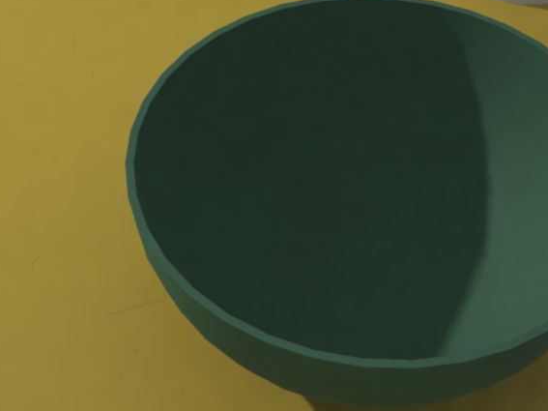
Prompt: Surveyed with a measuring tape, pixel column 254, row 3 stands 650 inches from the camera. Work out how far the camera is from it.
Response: About 24 inches, going by the photo. Is 650 inches a typo?

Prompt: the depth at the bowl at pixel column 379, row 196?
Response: Its depth is about 20.2 inches.

